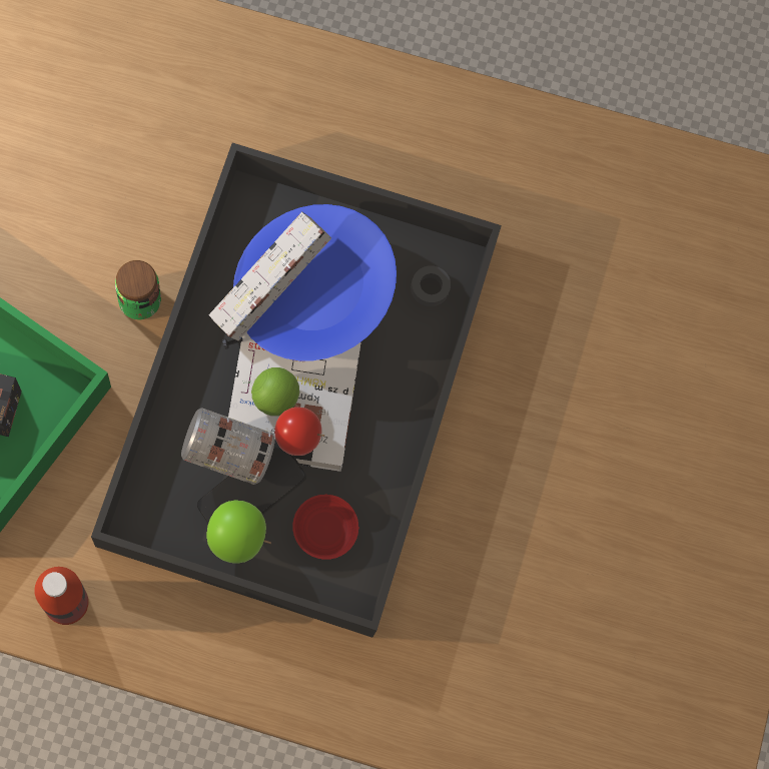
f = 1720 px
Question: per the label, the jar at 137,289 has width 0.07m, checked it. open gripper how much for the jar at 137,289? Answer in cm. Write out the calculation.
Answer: True size ≈ 7.0 cm (as stated)
There's nothing to calculate: the width is 7.0 cm.
